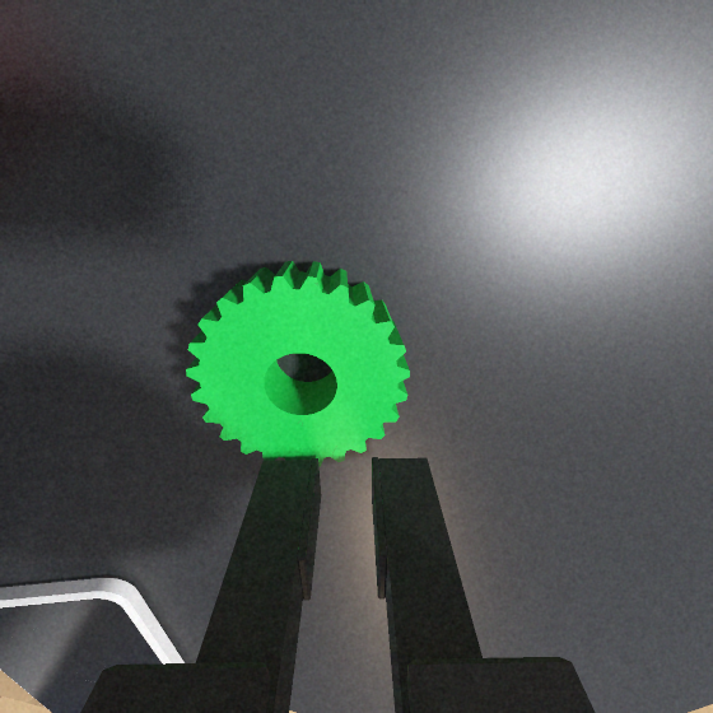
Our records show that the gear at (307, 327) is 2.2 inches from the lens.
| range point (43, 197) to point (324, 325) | 2 inches |
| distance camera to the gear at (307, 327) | 2.2 inches |
